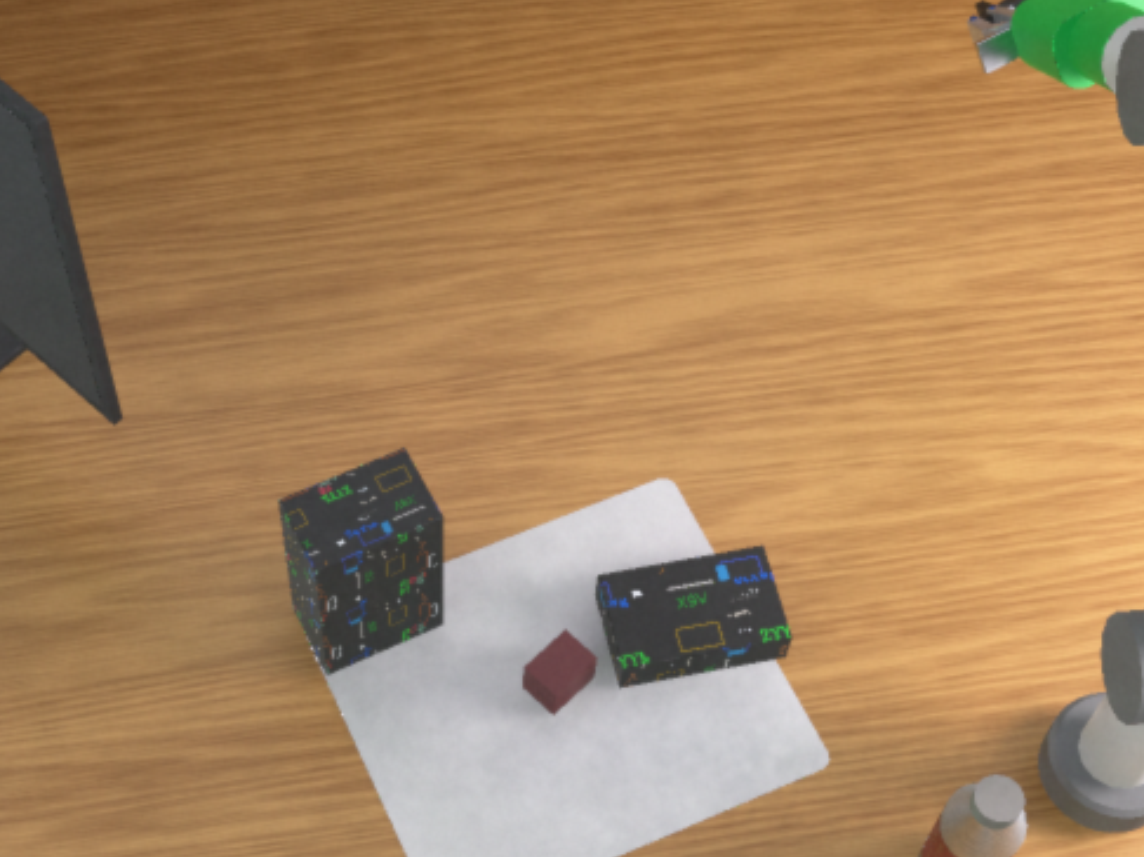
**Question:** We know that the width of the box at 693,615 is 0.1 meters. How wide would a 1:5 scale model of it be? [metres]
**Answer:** 0.02 meters.

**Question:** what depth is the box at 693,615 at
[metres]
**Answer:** About 1.83 meters.

